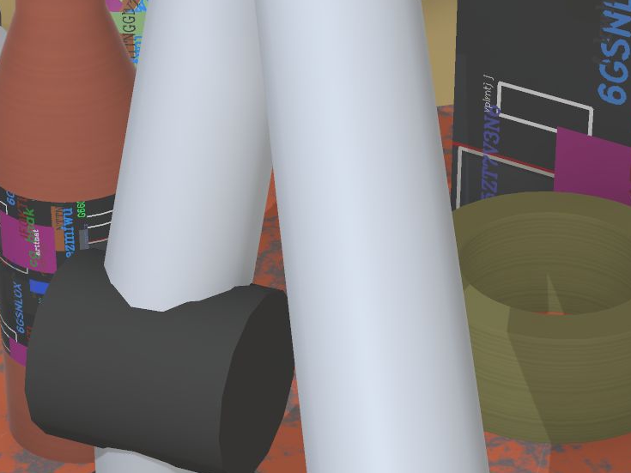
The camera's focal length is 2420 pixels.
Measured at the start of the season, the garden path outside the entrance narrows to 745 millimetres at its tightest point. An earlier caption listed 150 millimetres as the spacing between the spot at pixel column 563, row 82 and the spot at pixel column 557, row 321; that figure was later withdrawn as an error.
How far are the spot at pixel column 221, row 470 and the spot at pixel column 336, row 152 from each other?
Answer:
The distance is about 150 millimetres.
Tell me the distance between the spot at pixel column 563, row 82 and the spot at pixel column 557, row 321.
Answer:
I get 132 millimetres.
